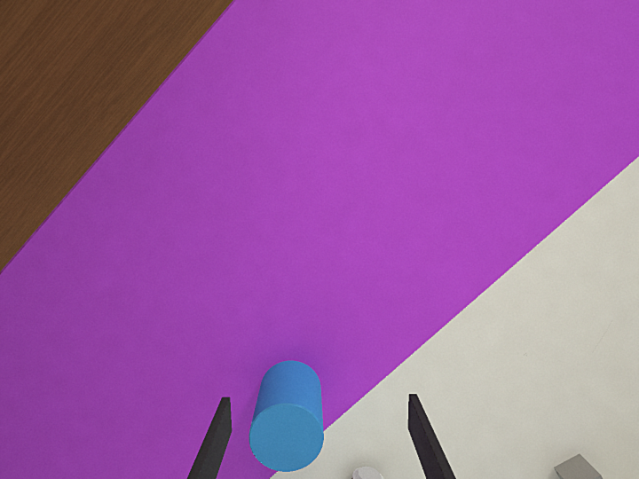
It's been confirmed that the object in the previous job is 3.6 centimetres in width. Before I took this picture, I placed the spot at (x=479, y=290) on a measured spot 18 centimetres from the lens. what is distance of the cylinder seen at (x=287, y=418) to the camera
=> 14.7 centimetres.
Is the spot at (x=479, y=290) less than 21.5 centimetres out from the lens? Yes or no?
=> yes
